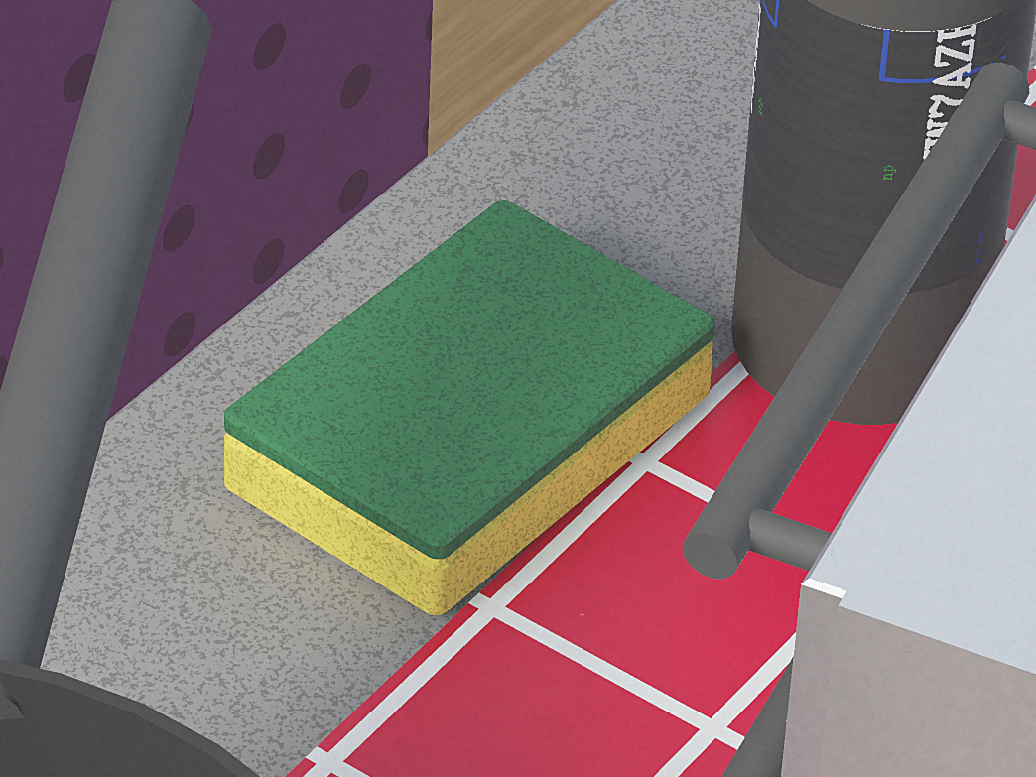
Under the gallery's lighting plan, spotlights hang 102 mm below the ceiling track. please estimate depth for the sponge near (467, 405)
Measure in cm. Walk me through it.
Actual size ≈ 6.8 cm
Edge pixels: (378, 292), (562, 514)
Size in pixels = √((562 - 378)² + (514 - 292)²) = 288 px
Focal length ≈ 5240 px
Distance = focal length · actual size / size in pixels = 5240 · 6.8 / 288 = 123.7 cm
